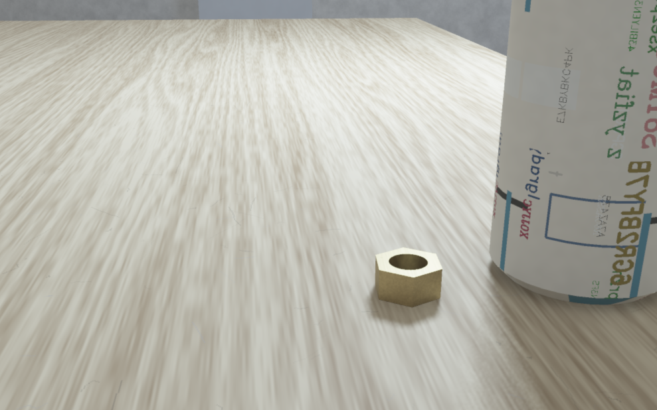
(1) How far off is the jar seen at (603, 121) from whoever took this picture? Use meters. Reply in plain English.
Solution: The depth of the jar seen at (603, 121) is 0.256m.
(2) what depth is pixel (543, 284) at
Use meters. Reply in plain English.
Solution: The camera depth at pixel (543, 284) is 0.286m.
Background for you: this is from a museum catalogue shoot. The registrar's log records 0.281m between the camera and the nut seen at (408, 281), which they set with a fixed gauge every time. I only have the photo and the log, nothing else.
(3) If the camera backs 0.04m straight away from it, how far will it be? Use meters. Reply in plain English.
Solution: That would be 0.321m.
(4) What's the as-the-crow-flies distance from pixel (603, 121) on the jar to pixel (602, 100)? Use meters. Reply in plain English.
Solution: The direct distance between pixel (603, 121) on the jar and pixel (602, 100) works out to 0.008m.
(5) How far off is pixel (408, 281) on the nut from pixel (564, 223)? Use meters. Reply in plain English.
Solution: In the real scene, pixel (408, 281) on the nut and pixel (564, 223) are separated by 0.064m, point to point.
